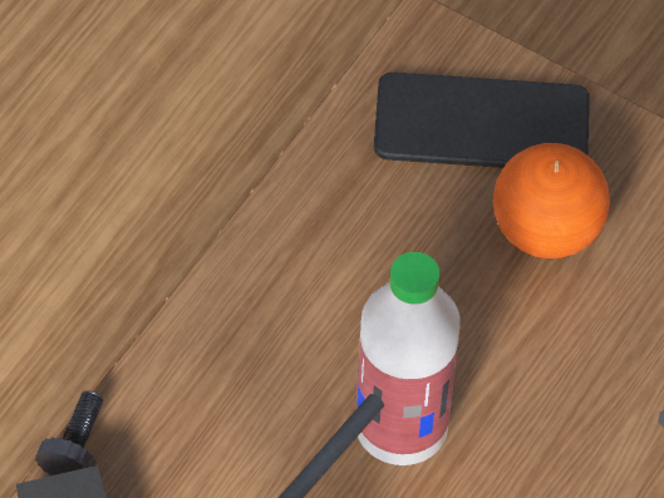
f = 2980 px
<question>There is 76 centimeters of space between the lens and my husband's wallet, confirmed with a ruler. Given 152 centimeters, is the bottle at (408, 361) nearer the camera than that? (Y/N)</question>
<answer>N</answer>
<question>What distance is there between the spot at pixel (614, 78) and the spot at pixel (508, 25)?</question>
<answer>12 centimeters</answer>
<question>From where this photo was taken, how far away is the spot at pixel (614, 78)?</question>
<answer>291 centimeters</answer>
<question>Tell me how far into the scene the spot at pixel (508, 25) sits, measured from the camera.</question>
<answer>294 centimeters</answer>
